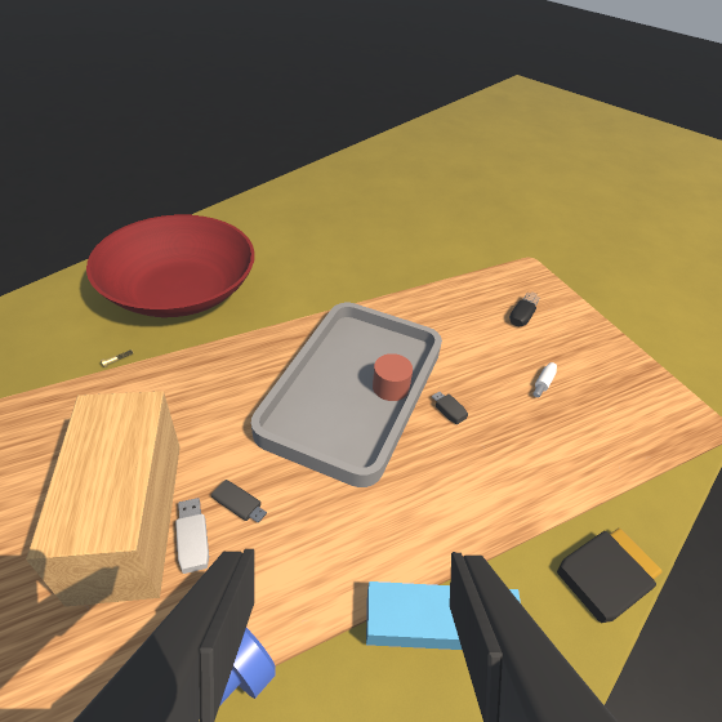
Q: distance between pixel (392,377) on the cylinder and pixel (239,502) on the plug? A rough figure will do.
Around 5 in.
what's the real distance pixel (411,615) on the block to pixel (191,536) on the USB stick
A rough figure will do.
Around 5 in.
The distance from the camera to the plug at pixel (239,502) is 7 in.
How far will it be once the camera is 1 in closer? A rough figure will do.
That would be 6 in.
